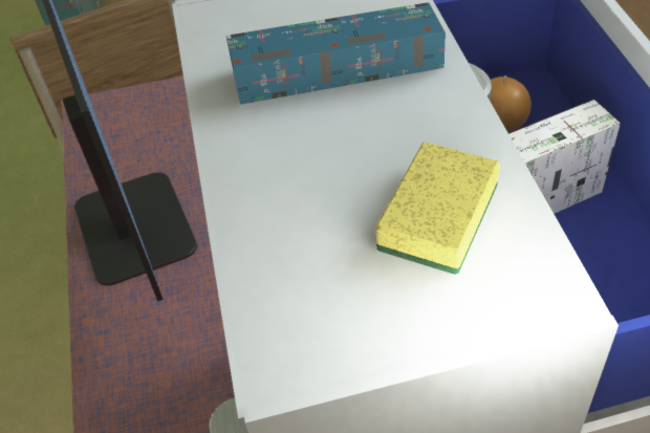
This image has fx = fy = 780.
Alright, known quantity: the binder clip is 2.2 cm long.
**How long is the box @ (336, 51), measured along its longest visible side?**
About 17.6 cm

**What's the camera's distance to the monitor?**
About 140.5 cm

